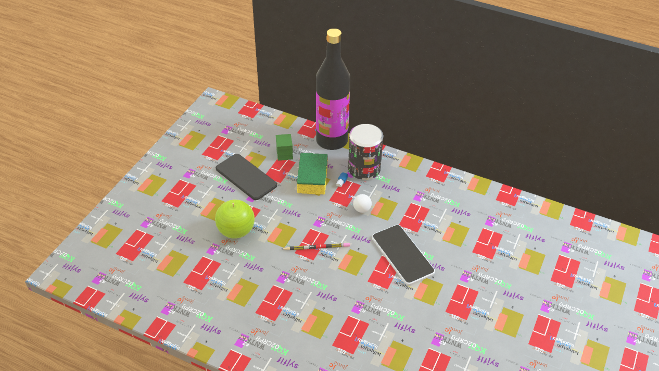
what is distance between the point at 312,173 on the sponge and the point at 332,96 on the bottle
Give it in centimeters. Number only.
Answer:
17
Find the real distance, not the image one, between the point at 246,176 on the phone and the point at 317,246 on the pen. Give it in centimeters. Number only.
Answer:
26
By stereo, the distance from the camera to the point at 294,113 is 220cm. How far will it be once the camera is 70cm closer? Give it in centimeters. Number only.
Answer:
150
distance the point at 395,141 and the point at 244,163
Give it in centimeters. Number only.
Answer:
55
